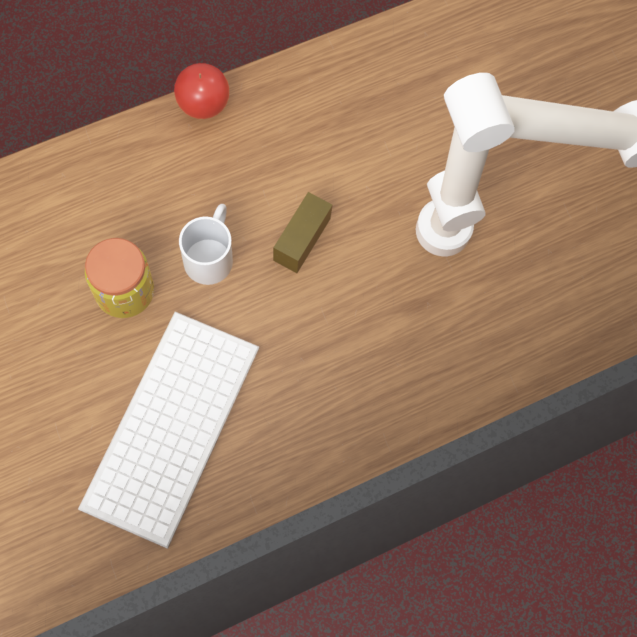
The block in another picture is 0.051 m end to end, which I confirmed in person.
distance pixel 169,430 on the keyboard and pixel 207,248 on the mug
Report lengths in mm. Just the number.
275

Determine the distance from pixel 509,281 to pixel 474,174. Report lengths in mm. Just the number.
268

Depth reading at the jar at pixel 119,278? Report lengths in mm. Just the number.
1388

